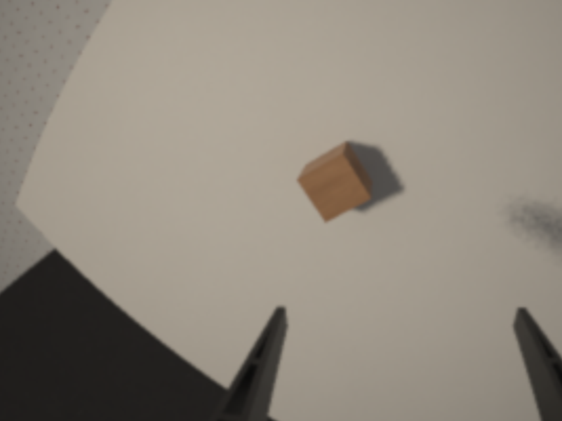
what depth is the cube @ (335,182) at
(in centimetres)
~28.7 cm

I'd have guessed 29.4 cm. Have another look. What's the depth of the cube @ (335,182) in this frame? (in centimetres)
~28.7 cm

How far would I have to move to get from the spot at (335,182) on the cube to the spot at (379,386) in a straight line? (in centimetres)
~24 cm

